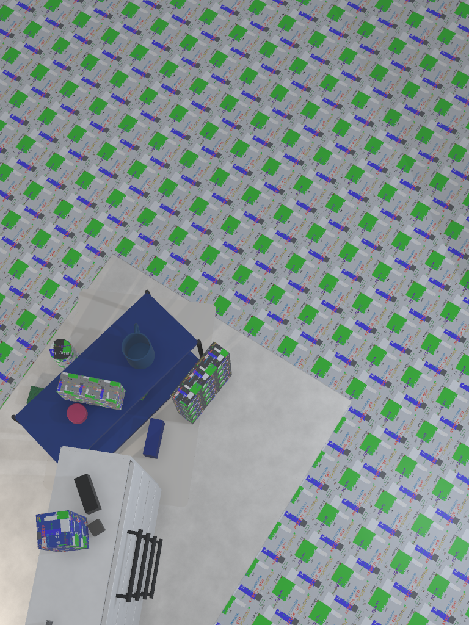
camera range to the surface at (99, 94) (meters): 3.96
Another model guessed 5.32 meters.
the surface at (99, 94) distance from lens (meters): 3.96
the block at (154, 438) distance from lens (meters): 2.66
